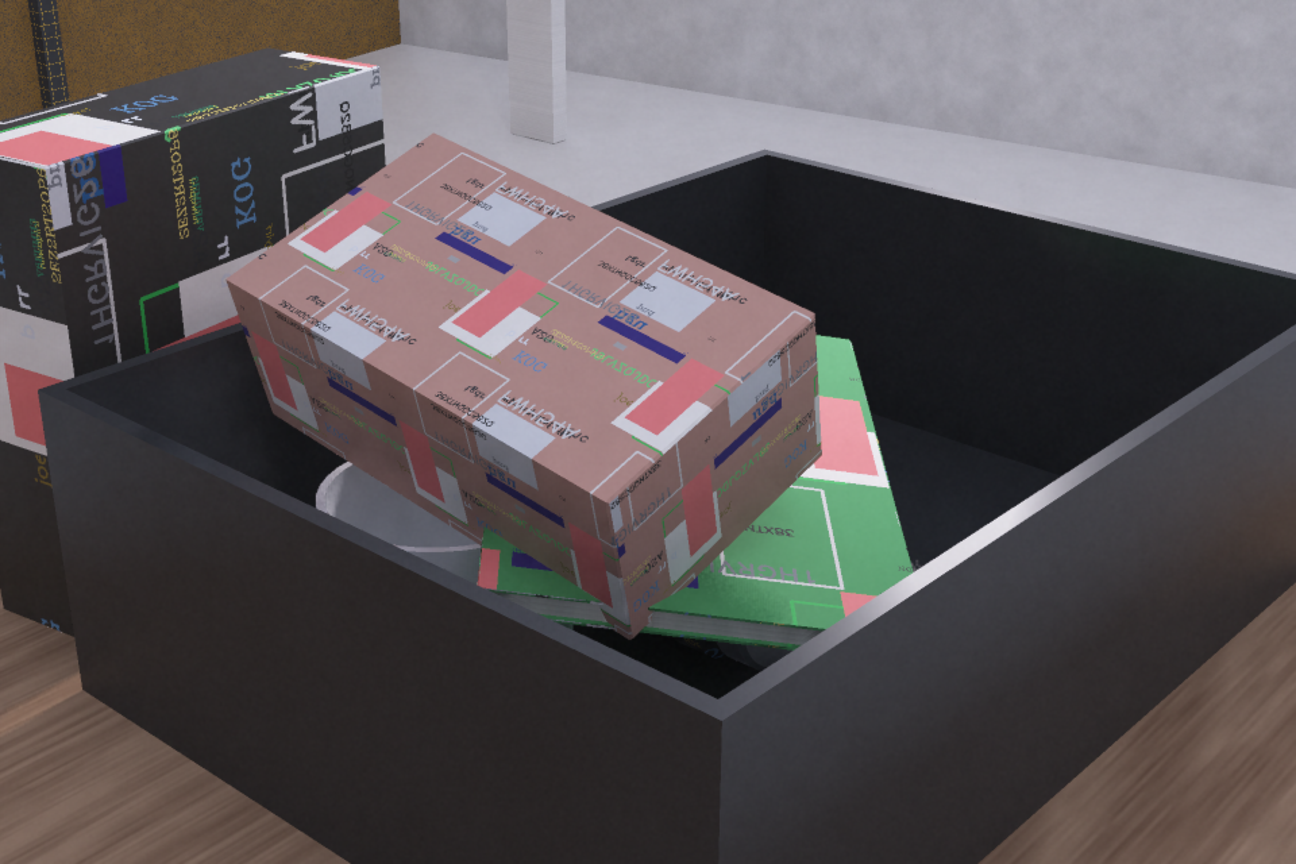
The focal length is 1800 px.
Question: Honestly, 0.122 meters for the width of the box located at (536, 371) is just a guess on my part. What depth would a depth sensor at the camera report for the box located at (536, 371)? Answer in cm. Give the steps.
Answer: Physical size ≈ 11.5 cm
Edges: (431, 513), (616, 221)
Size in the image = sqrt((616 - 431)^2 + (513 - 221)^2) = 346 px
Depth = focal length * physical size / size in the image = 1800 * 11.5 / 346 = 59.8 cm
